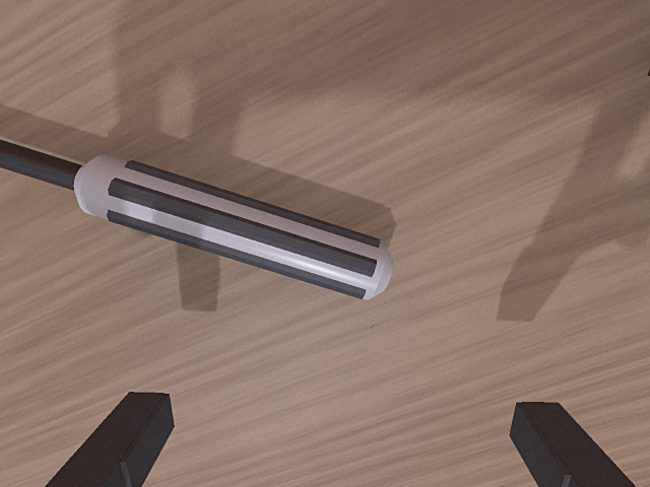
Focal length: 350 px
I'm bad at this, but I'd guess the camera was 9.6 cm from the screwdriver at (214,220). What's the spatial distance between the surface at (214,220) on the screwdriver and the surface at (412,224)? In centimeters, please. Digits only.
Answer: 5.1
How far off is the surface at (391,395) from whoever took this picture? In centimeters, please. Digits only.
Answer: 10.9
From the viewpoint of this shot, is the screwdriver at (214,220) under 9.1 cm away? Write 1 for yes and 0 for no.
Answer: 1
